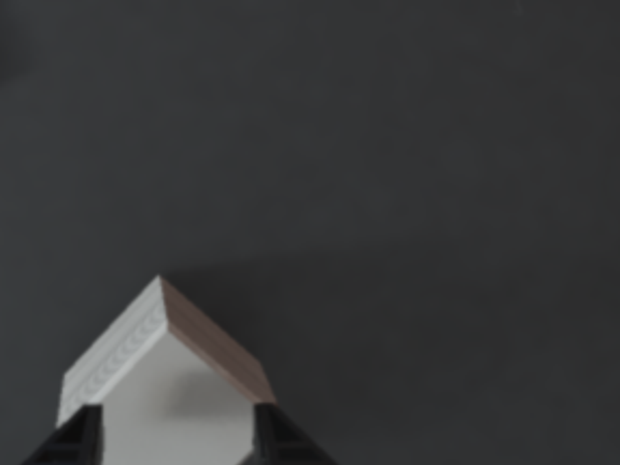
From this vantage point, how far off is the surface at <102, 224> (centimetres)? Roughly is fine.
21 cm
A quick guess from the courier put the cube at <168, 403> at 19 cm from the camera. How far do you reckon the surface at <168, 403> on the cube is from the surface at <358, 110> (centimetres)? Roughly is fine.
9 cm
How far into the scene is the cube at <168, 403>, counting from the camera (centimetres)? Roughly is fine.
18 cm
